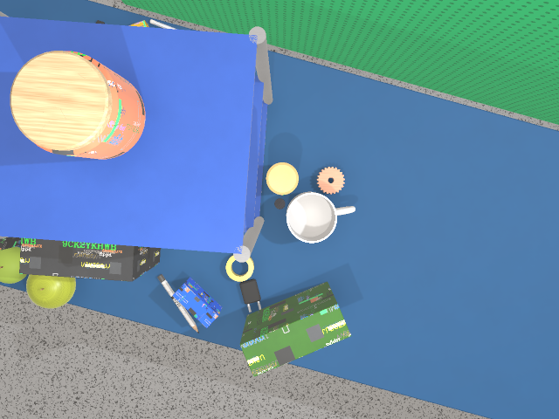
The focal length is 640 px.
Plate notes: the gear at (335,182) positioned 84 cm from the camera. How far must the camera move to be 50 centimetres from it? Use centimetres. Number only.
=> 34
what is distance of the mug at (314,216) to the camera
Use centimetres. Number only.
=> 85.5
